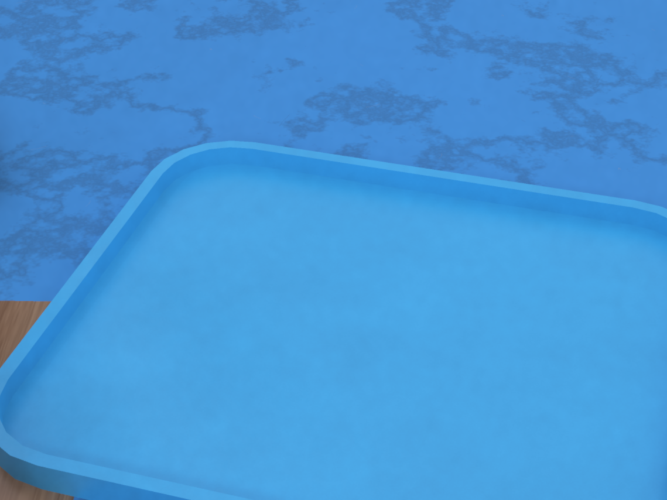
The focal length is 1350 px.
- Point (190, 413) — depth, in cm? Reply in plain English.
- The camera is 61 centimetres from point (190, 413).
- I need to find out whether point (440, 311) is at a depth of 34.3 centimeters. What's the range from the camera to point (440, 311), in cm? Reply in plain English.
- 66.8 centimetres or so.
